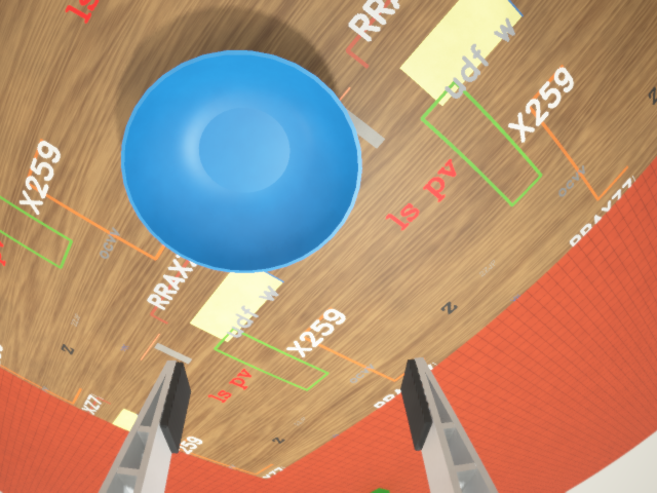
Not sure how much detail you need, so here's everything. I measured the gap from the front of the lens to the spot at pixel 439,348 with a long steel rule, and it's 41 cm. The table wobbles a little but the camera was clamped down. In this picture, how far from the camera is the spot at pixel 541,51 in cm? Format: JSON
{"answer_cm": 25.2}
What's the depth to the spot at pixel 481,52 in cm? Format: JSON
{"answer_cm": 25.2}
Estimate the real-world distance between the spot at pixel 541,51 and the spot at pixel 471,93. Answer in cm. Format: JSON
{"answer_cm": 6.5}
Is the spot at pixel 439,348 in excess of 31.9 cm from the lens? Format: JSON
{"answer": true}
